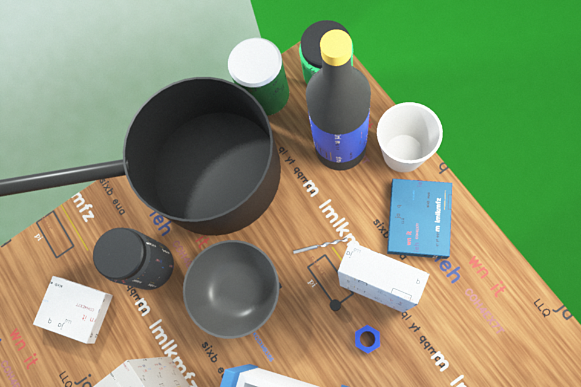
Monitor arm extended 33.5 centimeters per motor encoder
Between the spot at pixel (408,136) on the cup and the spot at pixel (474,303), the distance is 25.2 centimeters.
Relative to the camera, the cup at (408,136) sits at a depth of 83 centimeters.
